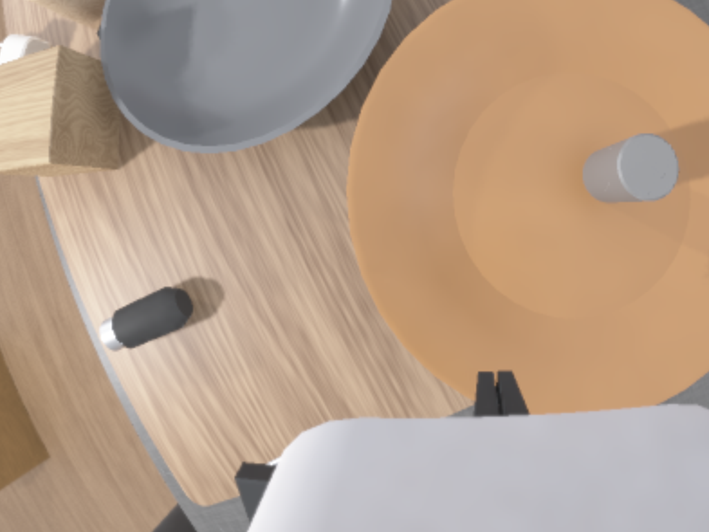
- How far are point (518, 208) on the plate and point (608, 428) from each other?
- I get 149 millimetres.
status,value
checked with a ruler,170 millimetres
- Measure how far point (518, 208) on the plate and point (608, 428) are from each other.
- Straight line: 170 millimetres.
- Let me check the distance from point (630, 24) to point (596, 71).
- 30 millimetres
